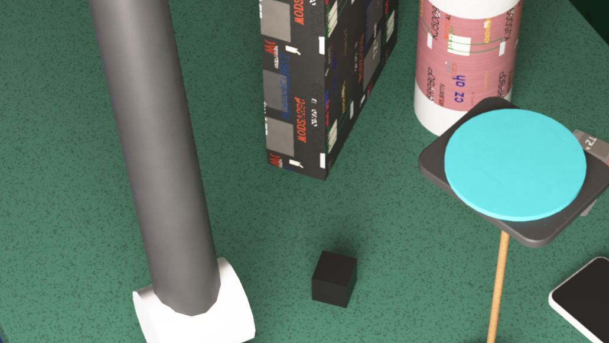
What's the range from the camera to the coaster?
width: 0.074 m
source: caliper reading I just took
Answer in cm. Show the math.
Real span = 7.4 cm (from the question)
Opposite edges: (445, 154), (584, 174)
Span in the image = sqrt((584 - 445)^2 + (174 - 154)^2) = 140 px
Focal length: about 1660 px
Depth = focal length * real span / span in the image = 1660 * 7.4 / 140 = 87.7 cm
